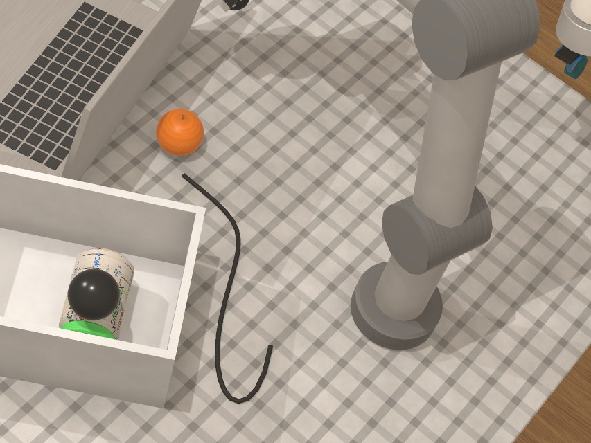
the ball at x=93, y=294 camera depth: 1.4 metres.
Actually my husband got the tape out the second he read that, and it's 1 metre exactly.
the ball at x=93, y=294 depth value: 1 metre.
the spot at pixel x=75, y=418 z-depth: 1 metre.
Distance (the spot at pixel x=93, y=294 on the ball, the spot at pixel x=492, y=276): 0.4 metres.
